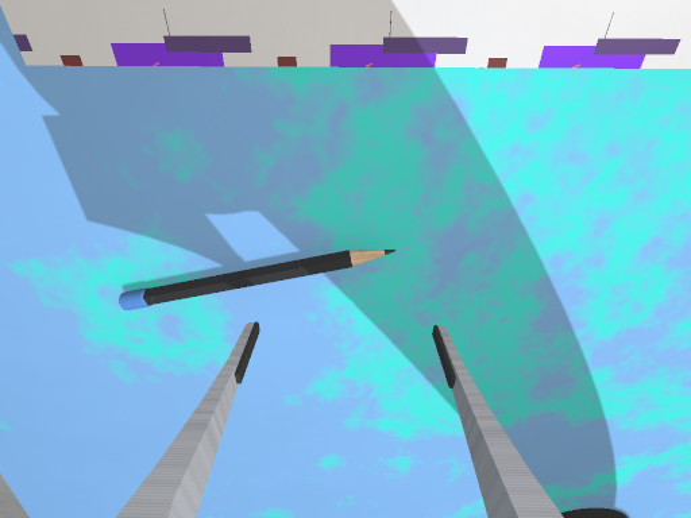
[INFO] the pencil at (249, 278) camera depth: 0.13m
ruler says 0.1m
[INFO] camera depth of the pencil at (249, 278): 0.1m
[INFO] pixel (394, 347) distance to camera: 0.12m
